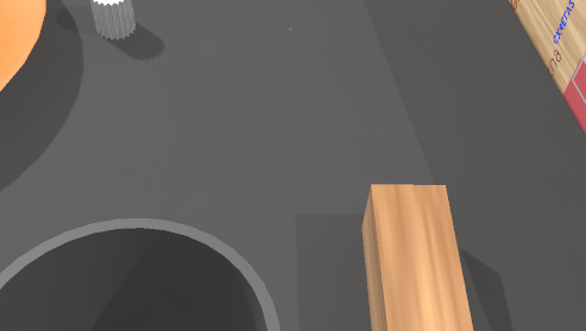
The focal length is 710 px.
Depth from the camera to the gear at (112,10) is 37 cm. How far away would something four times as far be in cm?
148 cm
